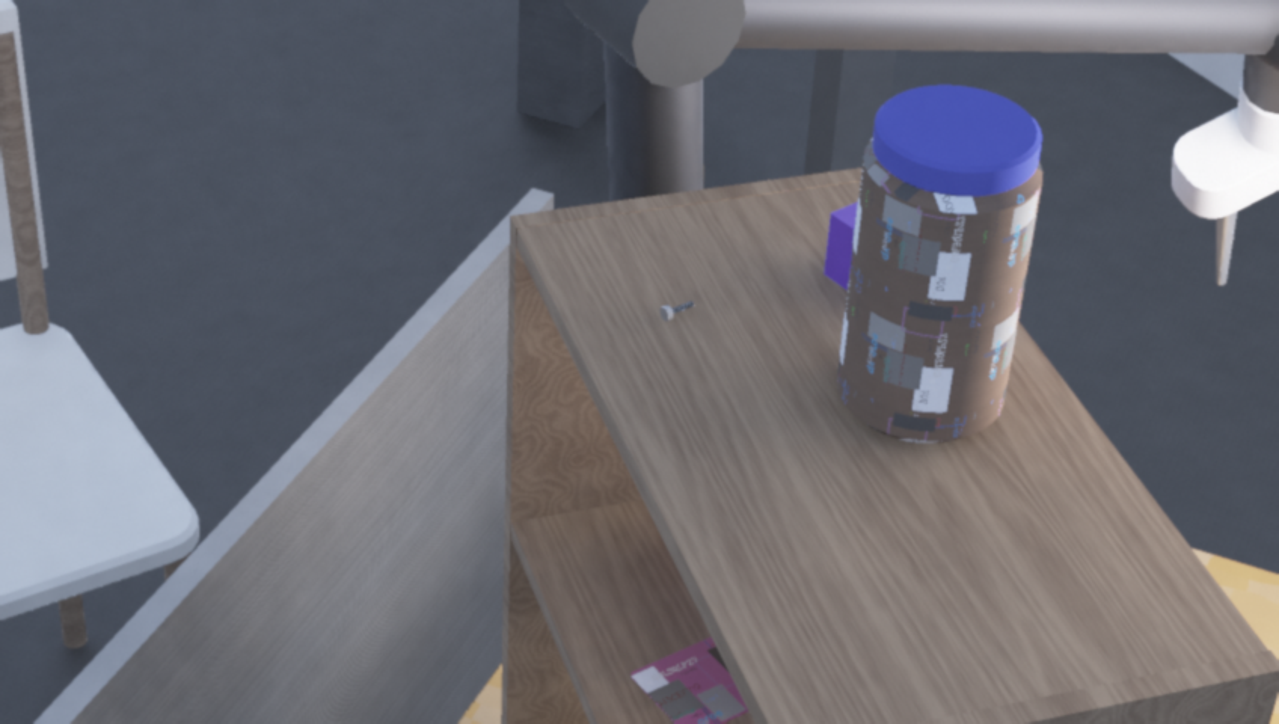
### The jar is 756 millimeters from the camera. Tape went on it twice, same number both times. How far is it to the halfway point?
378 millimeters.

